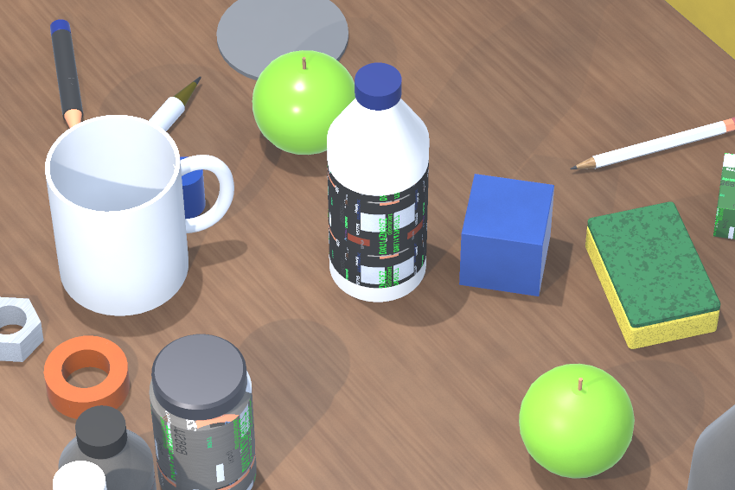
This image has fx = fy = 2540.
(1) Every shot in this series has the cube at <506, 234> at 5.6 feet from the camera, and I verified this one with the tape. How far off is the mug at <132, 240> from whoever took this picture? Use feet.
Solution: 5.5
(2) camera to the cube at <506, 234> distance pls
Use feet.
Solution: 5.6
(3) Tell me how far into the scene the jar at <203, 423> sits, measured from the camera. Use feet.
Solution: 5.1
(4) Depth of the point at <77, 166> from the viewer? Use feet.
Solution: 5.7
